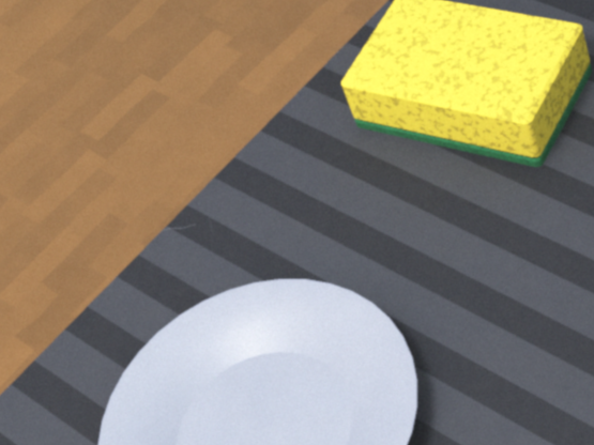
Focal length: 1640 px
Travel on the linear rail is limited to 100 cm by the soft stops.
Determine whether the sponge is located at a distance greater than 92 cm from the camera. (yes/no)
no
